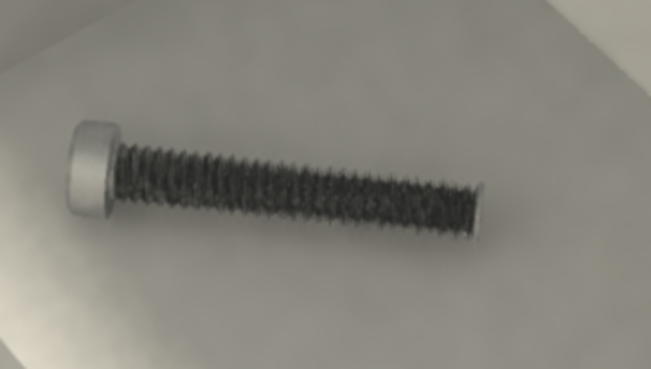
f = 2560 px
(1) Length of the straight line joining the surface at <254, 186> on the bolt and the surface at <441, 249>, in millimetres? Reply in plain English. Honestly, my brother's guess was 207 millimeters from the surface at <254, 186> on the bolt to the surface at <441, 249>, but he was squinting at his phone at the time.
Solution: Roughly 33 millimeters.
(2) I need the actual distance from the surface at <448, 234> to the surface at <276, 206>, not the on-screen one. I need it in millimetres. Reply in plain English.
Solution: Close to 29 millimeters.
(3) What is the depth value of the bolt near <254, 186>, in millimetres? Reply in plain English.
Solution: Somewhere near 404 millimeters.
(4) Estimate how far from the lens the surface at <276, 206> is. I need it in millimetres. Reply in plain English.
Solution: About 407 millimeters.
